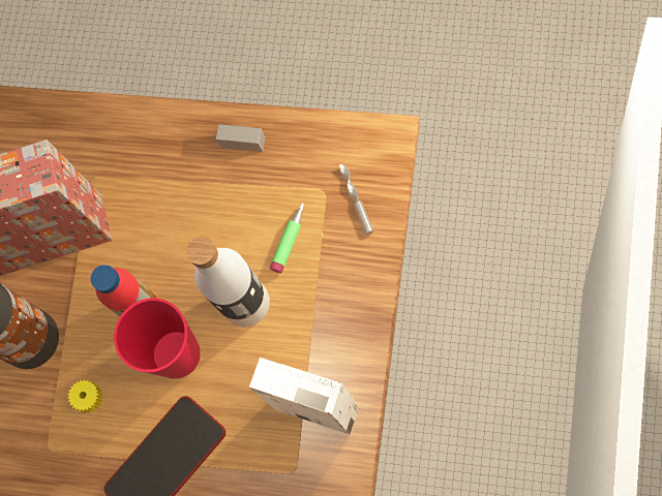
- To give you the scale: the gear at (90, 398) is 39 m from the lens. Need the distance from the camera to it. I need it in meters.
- About 1.47 m, going by the photo. Is 39 m a typo?
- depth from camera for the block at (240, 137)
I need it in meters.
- 1.53 m
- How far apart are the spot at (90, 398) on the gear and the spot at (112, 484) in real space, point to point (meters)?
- 0.1 m
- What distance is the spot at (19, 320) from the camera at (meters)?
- 1.39 m
